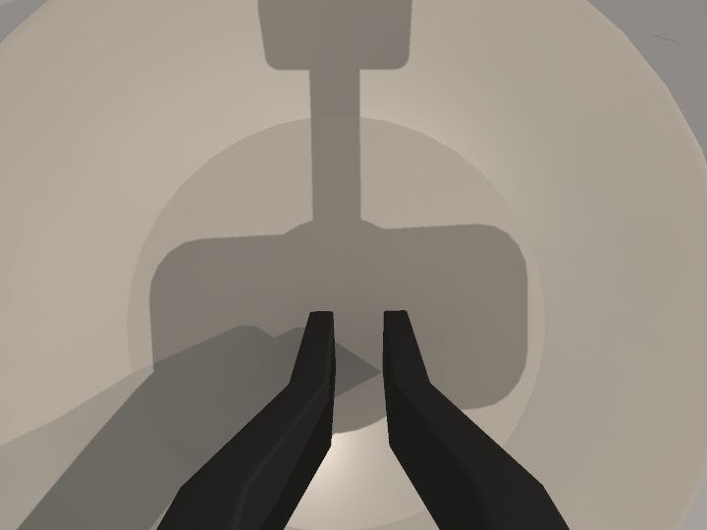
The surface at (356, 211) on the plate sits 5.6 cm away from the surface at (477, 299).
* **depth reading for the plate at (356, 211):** 14.4 cm
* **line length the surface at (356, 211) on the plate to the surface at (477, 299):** 5.6 cm
